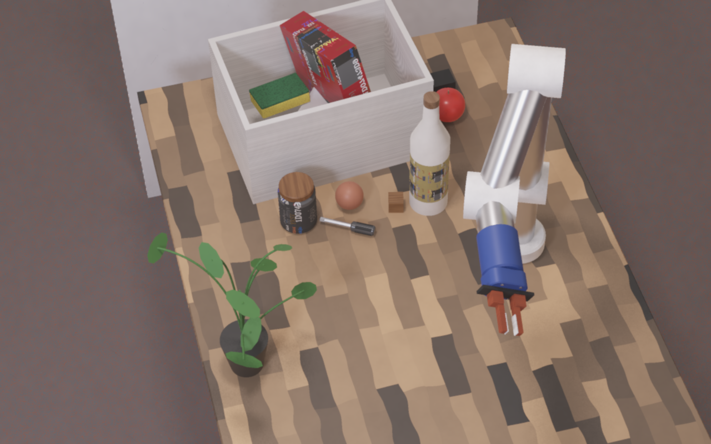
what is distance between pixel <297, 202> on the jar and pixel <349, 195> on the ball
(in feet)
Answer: 0.4 ft.
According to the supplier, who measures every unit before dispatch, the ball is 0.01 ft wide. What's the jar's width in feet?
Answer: 0.2 ft.
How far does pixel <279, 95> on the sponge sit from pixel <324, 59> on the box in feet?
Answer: 0.5 ft.
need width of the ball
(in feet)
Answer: It looks closer to 0.2 ft, so I'd double-check that 0.01 ft.
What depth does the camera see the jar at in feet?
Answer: 9.8 ft.
